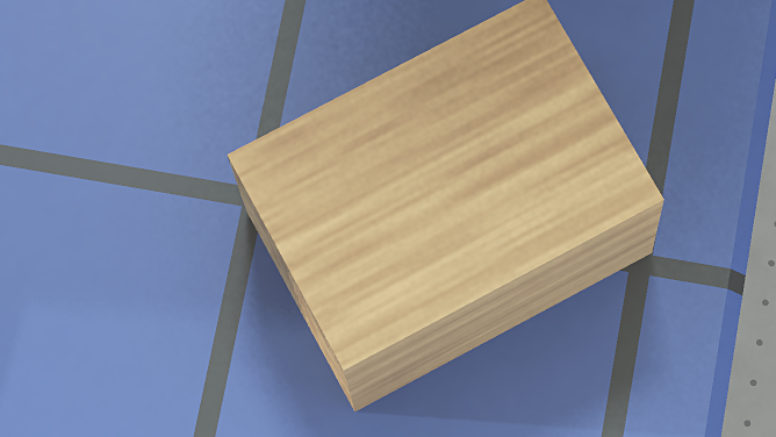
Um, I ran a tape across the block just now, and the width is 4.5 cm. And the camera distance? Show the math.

True size ≈ 4.5 cm, as given
Endpoints: (287, 285), (612, 111)
Size in the image = √((612 - 287)² + (285 - 111)²) = 369 px
Focal length ≈ 2600 px
Depth = focal length × true size / size in the image = 2600 × 4.5 / 369 = 31.7 cm
